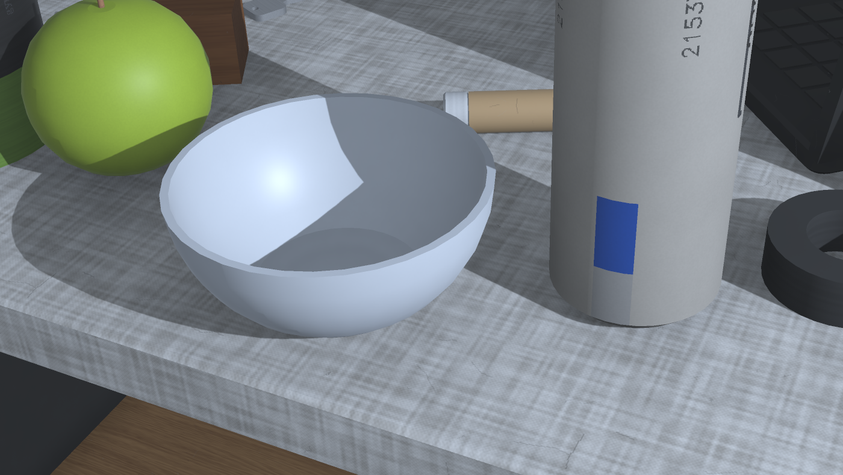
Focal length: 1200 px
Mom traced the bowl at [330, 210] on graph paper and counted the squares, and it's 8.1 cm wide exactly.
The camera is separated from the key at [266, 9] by 48.1 cm.
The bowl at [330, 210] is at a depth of 35.5 cm.
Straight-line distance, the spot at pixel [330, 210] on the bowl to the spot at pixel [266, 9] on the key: 15.6 cm.
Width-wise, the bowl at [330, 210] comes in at 8.1 cm.
